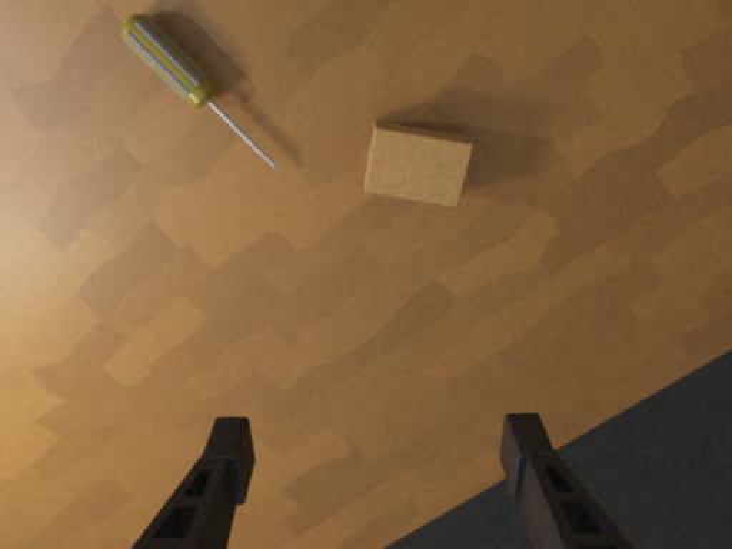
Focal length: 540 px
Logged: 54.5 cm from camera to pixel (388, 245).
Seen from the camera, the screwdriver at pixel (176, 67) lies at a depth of 44.7 cm.
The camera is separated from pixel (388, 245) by 54.5 cm.
